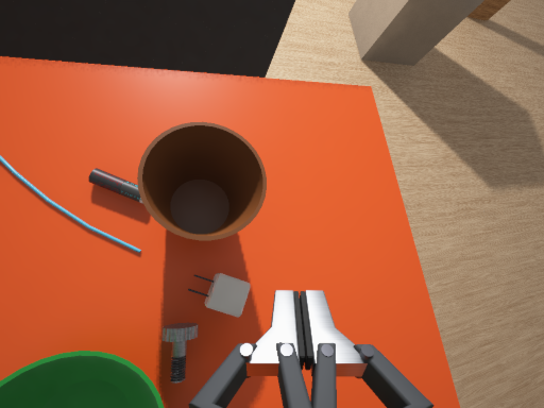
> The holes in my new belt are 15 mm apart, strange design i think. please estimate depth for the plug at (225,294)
approx. 227 mm
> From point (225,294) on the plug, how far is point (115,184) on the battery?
approx. 139 mm
